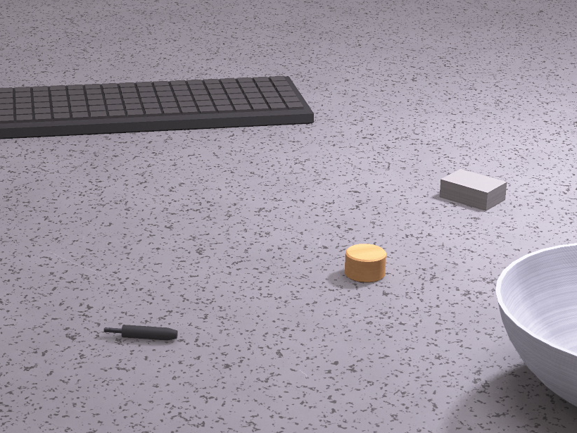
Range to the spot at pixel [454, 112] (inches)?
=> 57.3 in.
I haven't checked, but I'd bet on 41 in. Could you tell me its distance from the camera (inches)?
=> 57.3 in.
